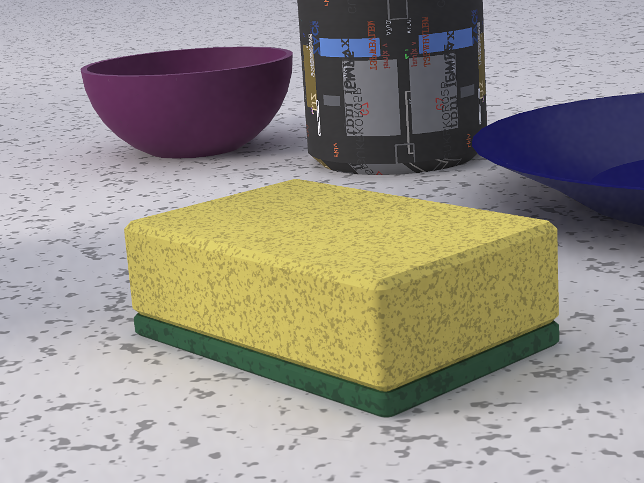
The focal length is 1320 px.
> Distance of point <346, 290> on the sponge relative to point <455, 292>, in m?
0.028 meters
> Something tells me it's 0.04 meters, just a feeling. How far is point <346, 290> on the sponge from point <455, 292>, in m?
0.028 meters
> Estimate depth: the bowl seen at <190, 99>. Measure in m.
0.589 meters
